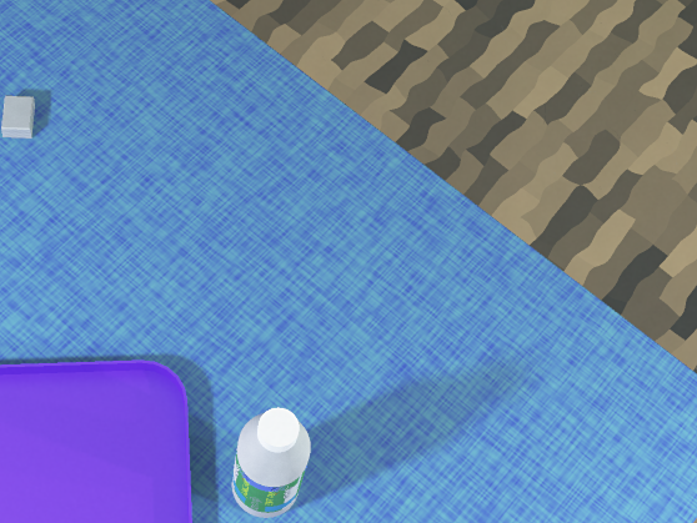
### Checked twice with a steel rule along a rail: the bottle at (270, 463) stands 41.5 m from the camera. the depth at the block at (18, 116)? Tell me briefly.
Estimated at 49.9 inches.

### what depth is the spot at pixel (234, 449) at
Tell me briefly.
About 46.2 inches from the camera.

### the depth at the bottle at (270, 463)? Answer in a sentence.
I think there's been a mix-up: it looks like 41.5 inches, not 41.5 m.

